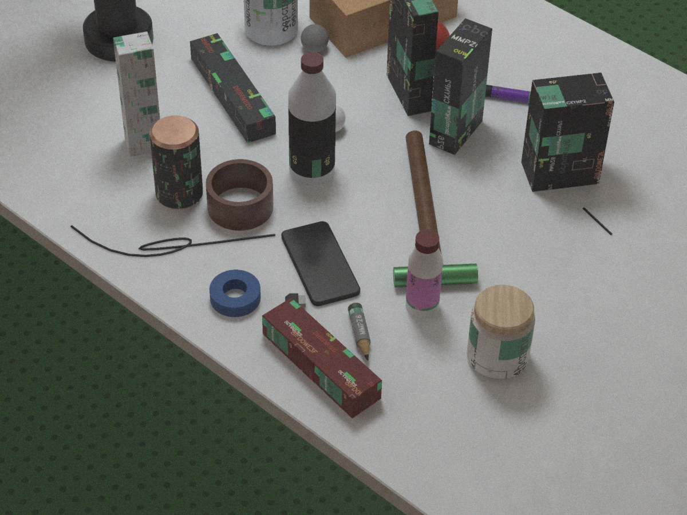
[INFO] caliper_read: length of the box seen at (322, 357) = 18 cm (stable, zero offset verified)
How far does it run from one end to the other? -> 18 cm
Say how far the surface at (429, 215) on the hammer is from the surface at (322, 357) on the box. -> Roughly 30 cm
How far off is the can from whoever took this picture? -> Roughly 209 cm
